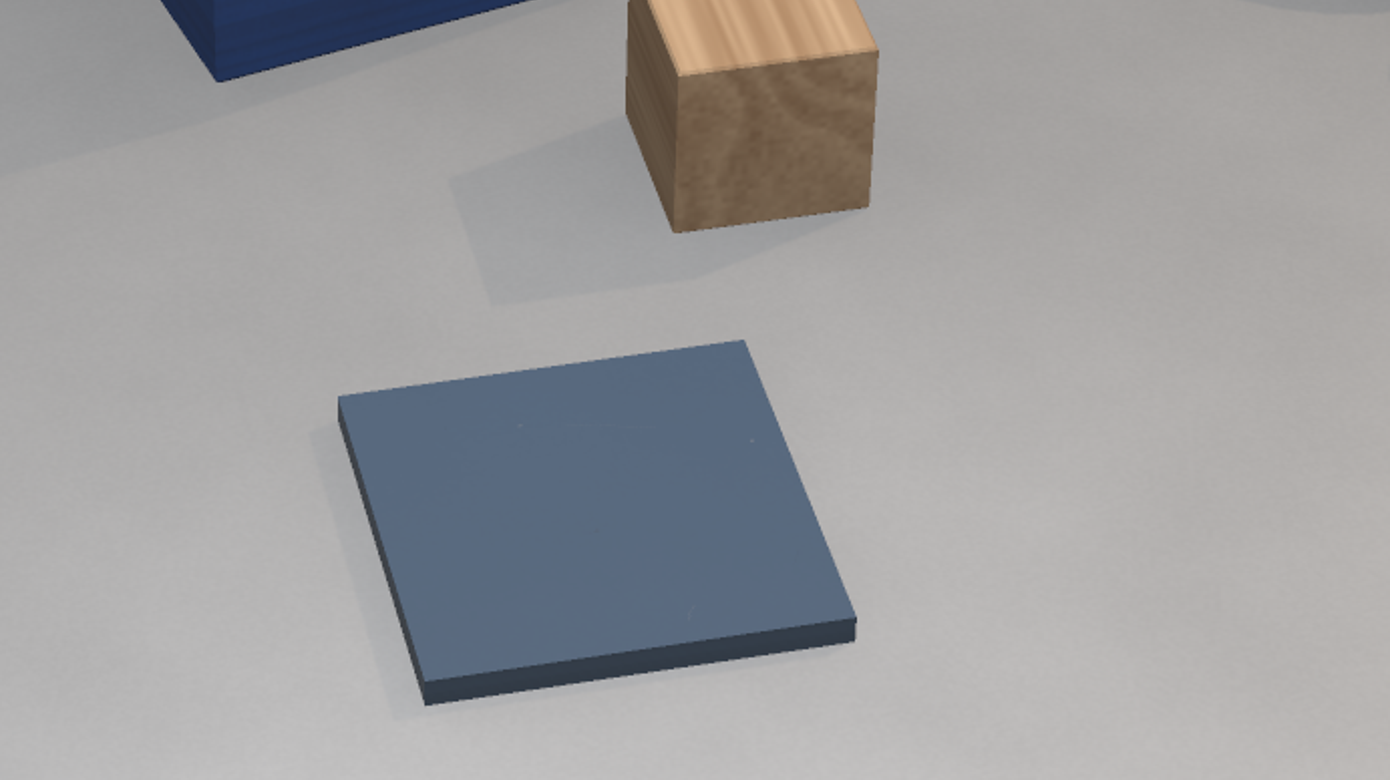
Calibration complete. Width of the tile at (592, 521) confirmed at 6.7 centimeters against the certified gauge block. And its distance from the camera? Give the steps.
Real size ≈ 6.7 cm, as given
Edges: (378, 551), (804, 488)
Size in pixels = sqrt((804 - 378)^2 + (551 - 488)^2) = 431 px
Focal length ≈ 5370 px
Distance from the camera = focal length * real size / size in pixels = 5370 * 6.7 / 431 = 83.5 cm
